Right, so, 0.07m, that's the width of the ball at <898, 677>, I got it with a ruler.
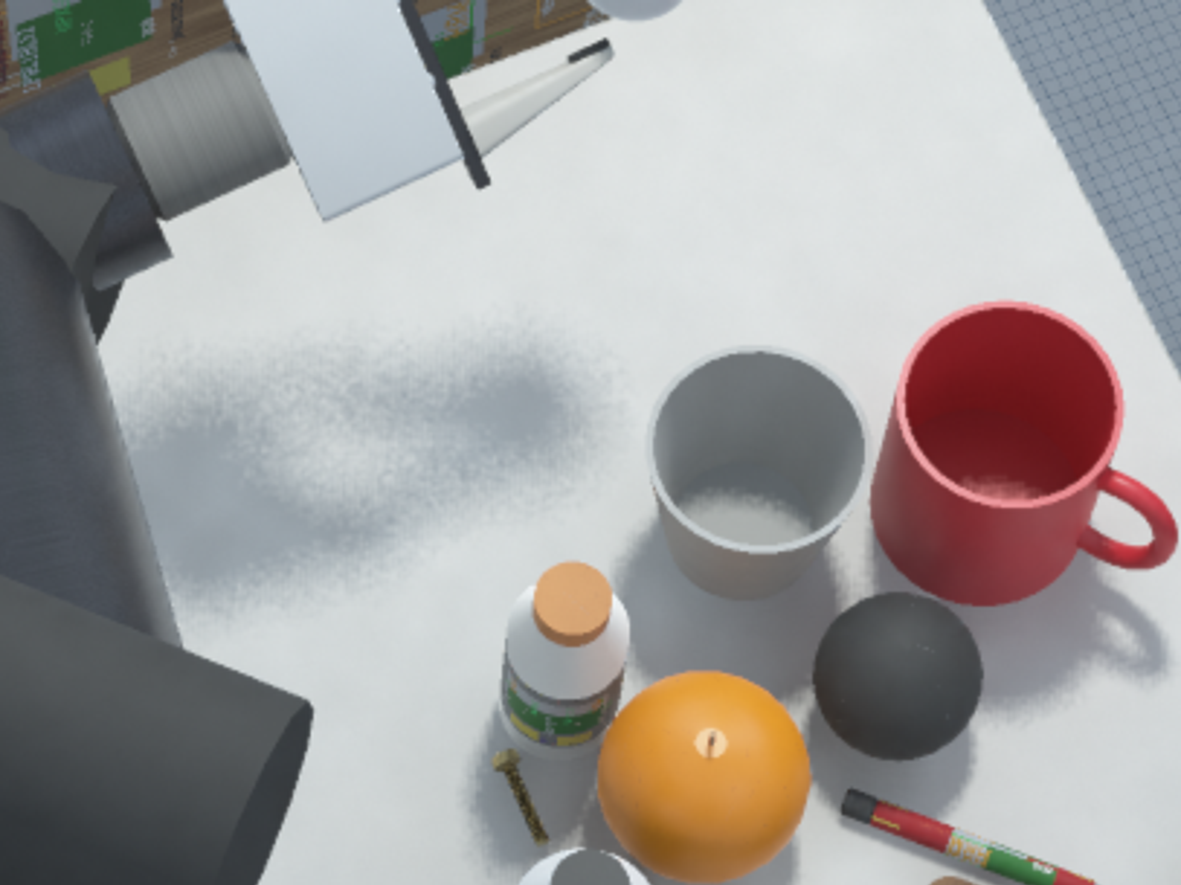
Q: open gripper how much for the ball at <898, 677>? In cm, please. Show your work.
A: Actual size = 7.0 cm, as given
No estimate is needed, so the answer is 7.0 cm.
